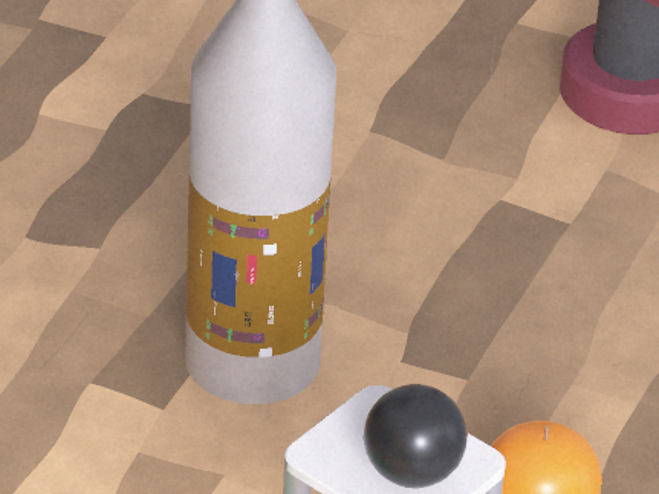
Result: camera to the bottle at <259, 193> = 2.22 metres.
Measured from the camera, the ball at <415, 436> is 1.96 metres away.
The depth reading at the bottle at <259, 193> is 2.22 metres.
